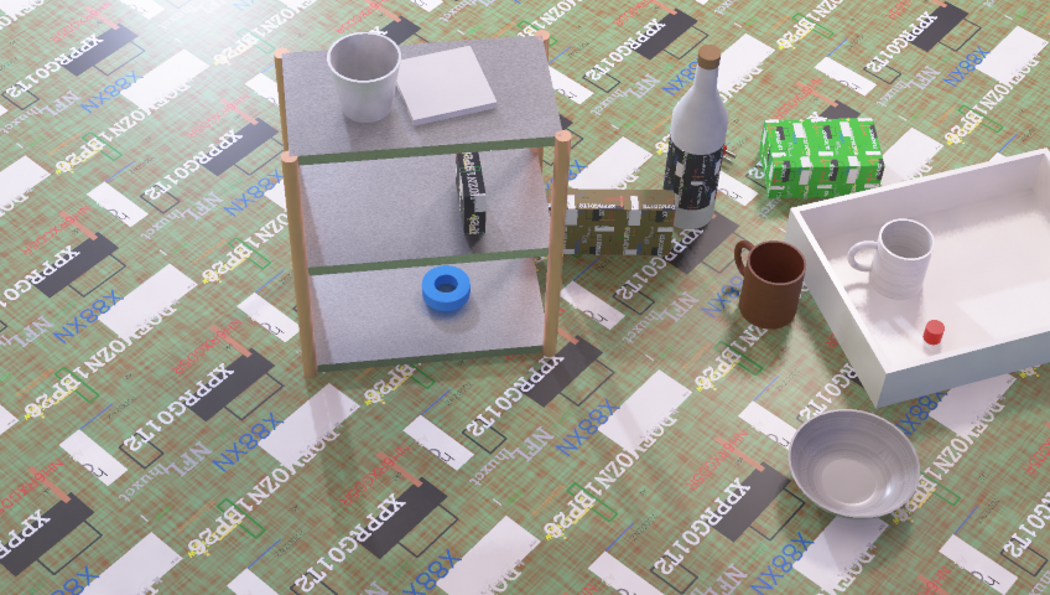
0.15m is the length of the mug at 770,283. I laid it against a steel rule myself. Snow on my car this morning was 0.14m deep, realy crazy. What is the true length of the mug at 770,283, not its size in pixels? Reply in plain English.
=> The span of the mug at 770,283 along its longest direction is 0.15m.
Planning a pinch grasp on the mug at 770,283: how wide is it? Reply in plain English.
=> In reality, the mug at 770,283 is 0.1m wide.
